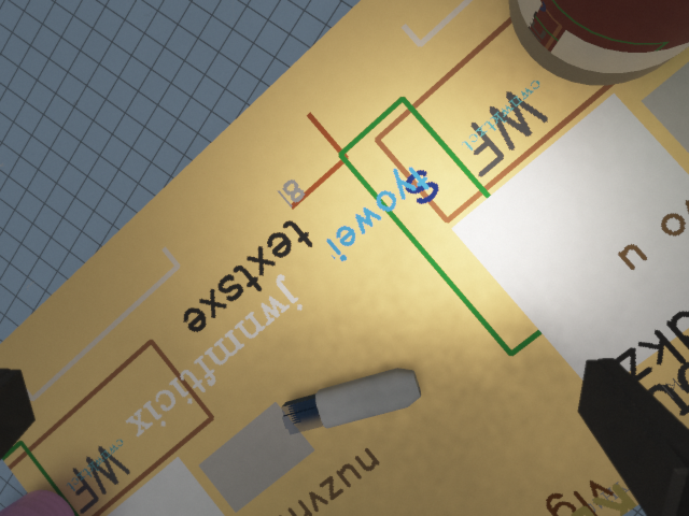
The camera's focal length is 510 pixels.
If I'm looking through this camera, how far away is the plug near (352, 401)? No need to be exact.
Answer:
20 centimeters
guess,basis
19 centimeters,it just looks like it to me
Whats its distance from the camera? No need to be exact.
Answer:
20 centimeters
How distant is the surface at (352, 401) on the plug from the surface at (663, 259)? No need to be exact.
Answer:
13 centimeters
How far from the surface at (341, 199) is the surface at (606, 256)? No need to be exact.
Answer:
10 centimeters
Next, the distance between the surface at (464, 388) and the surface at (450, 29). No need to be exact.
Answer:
14 centimeters
